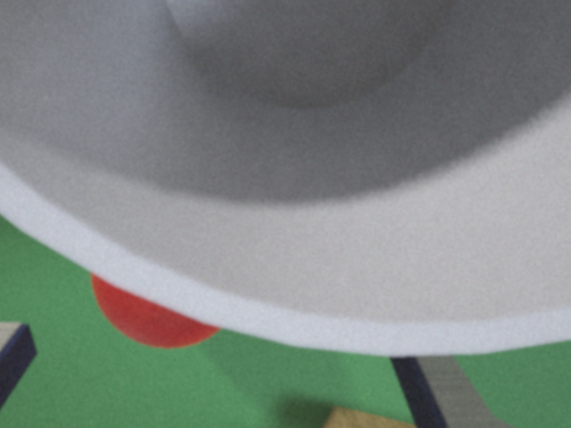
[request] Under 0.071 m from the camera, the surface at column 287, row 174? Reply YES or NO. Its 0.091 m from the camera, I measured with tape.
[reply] NO
